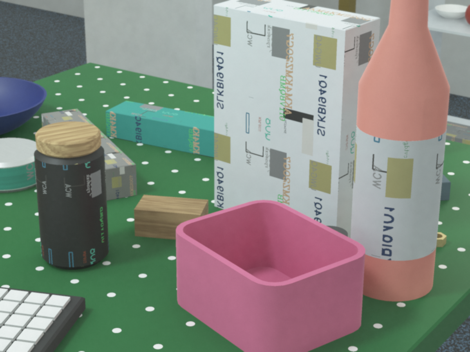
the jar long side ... 136 millimetres
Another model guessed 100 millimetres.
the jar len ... 136 millimetres
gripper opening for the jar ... 62 millimetres
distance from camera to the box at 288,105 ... 990 millimetres
